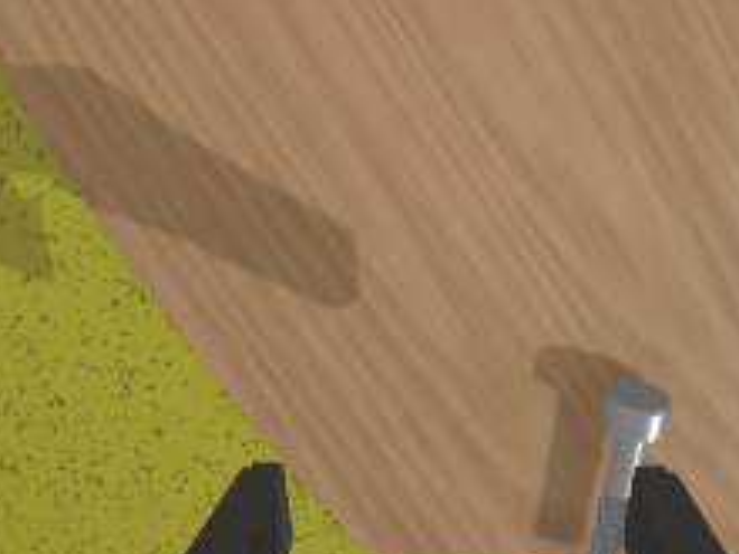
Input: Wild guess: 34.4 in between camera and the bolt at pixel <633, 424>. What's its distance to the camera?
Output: 6.6 in.
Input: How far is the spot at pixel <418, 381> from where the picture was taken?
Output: 7.3 in.
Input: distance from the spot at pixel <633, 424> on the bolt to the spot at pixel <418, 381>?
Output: 1.9 in.
